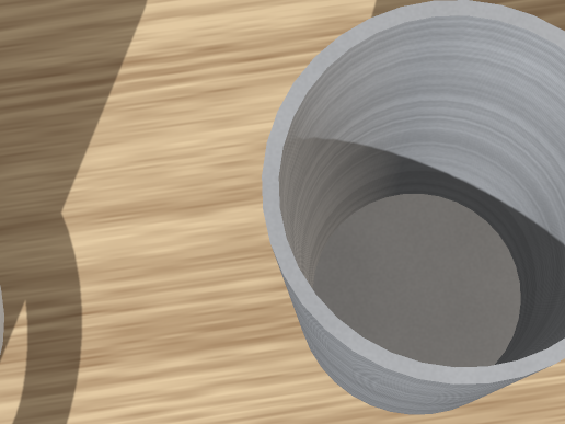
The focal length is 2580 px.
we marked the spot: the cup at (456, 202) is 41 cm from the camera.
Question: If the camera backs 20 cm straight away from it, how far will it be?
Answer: 61 cm

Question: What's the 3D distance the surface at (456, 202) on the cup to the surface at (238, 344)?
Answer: 4.1 cm

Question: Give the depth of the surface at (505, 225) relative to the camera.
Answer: 40.5 cm

